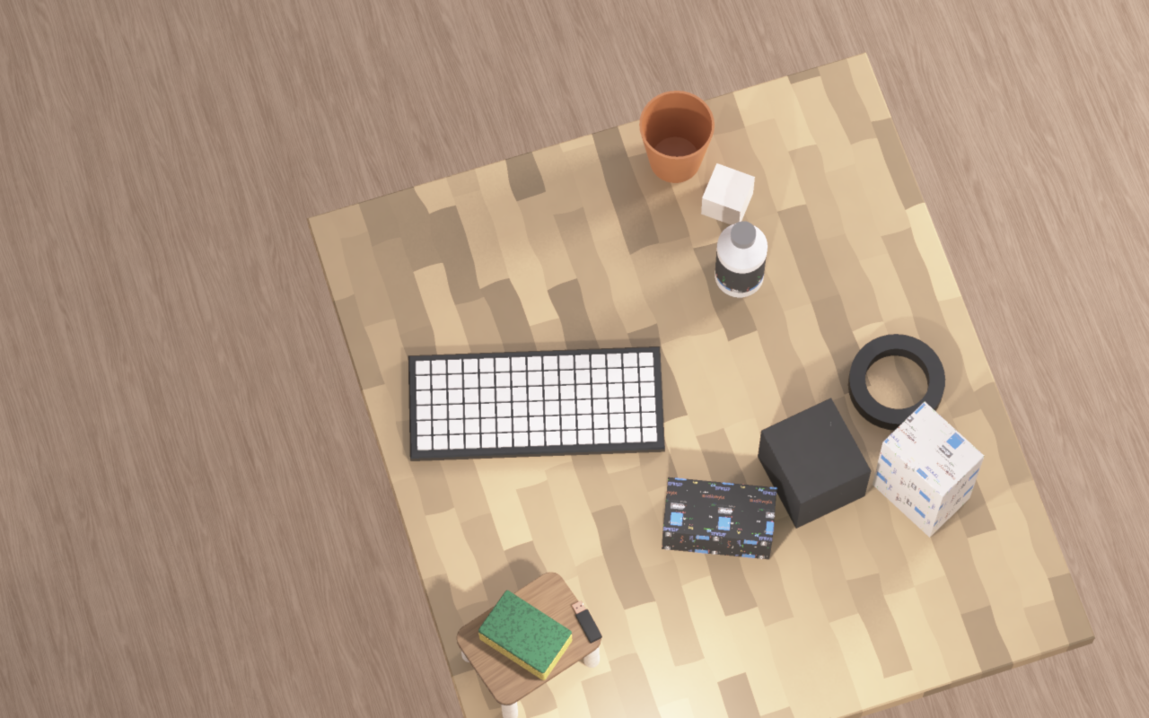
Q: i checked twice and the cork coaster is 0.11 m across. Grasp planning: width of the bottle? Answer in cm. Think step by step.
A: Depth ~ 371.4 cm
Endpoints: (716, 256), (765, 261)
Apparent span = sqrt((765 - 716)**2 + (261 - 256)**2) = 49 px
Focal length ~ 3150 px
Actual span = depth * apparent span / focal length = 371.4 * 49 / 3150 = 5.8 cm
